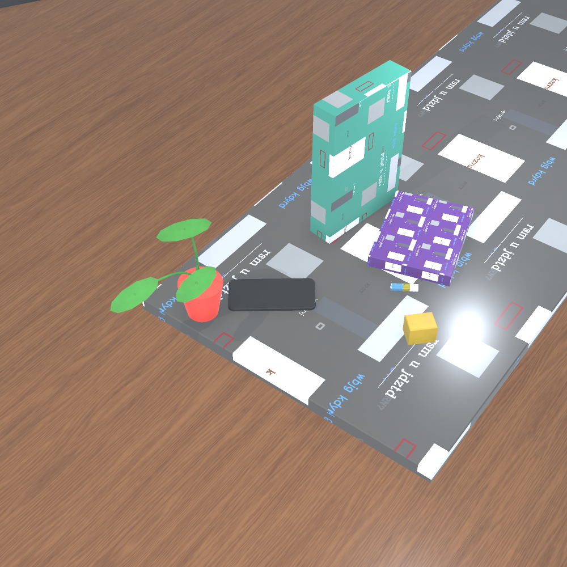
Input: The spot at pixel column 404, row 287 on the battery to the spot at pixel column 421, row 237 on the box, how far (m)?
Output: Around 0.13 meters.
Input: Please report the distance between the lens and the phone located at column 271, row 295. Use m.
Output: That's 1.62 meters.
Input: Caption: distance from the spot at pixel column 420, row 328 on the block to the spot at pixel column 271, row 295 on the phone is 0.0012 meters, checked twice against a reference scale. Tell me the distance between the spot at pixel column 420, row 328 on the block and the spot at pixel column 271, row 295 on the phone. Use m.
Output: Roughly 0.28 meters. The 0.0012 meters figure must have the wrong number or unit.
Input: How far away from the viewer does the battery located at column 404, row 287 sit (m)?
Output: Roughly 1.63 meters.
